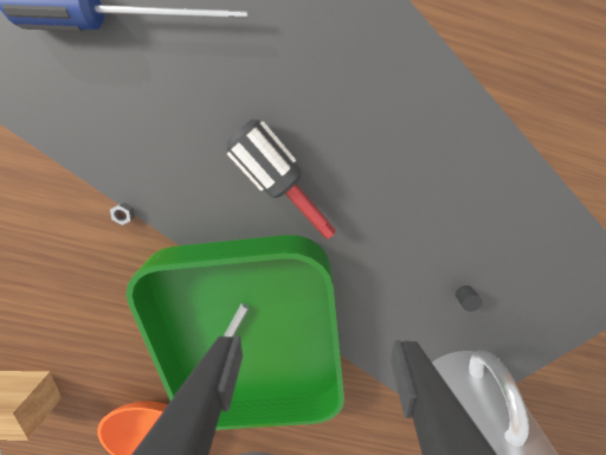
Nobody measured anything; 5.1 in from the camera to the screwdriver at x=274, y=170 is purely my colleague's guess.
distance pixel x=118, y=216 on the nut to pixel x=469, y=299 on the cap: 10.3 in
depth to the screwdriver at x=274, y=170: 7.3 in
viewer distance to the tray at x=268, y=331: 10.5 in
